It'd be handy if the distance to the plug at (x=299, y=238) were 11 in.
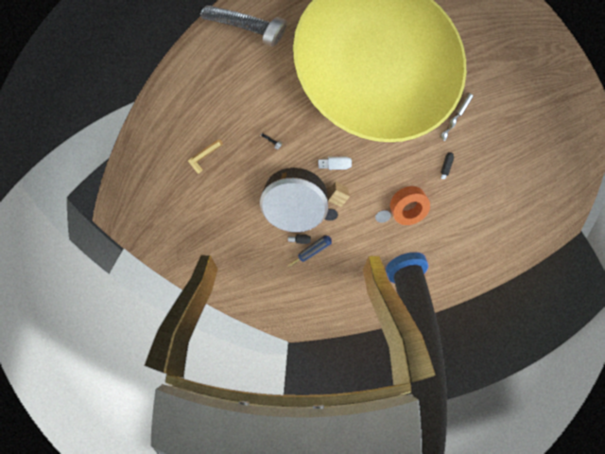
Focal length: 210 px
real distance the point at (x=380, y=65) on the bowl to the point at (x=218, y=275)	19 in.
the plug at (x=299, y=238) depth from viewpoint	13 in.
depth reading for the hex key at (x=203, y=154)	9 in.
